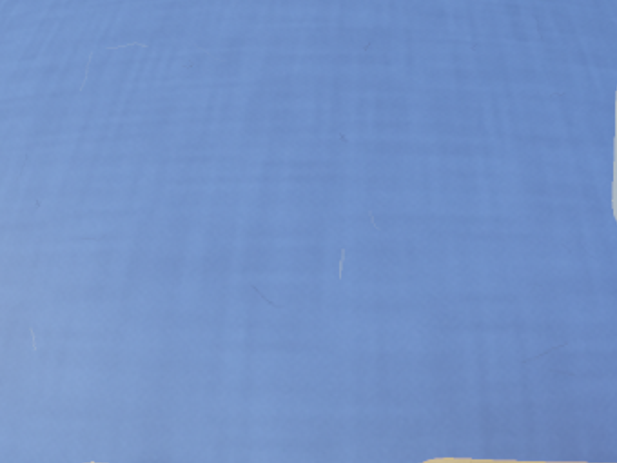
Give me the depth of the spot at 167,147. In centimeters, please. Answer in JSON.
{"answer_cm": 17.3}

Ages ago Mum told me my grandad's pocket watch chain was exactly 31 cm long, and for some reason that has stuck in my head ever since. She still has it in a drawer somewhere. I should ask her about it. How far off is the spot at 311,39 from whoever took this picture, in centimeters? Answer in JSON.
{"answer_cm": 19.6}

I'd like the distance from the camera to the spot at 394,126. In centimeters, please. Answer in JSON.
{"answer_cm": 17.2}

